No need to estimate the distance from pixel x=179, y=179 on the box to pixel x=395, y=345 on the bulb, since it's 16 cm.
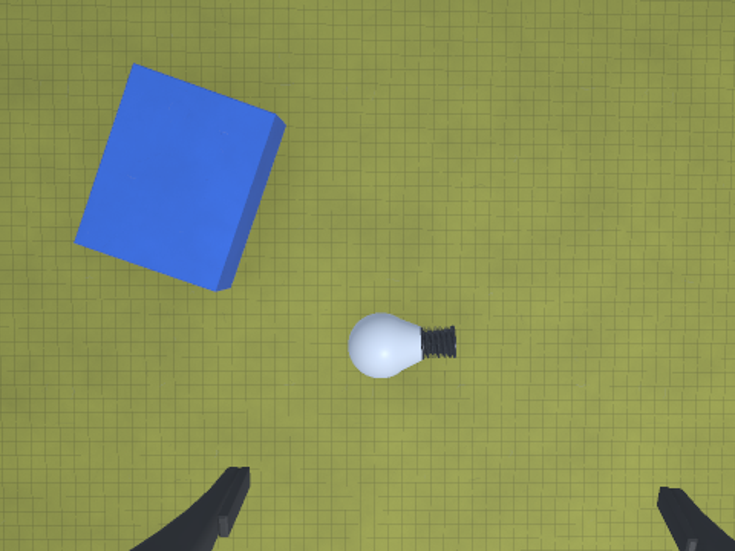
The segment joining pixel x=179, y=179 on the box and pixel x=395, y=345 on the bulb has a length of 16 cm.
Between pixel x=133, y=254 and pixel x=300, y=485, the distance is 18.2 cm.
